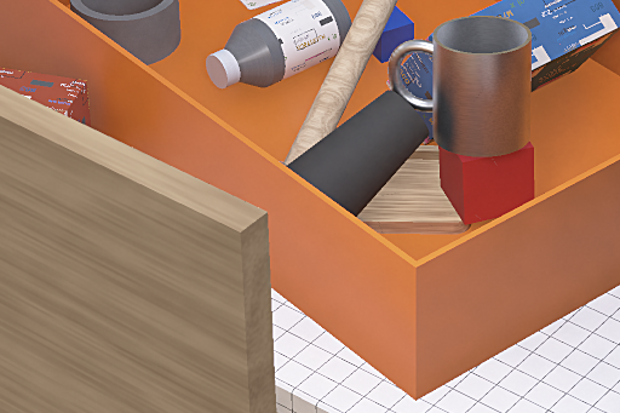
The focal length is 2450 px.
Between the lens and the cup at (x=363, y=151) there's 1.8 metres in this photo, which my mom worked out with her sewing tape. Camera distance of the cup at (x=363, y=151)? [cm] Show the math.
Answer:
Depth ≈ 180.0 cm, as given
So the depth is 180.0 cm.
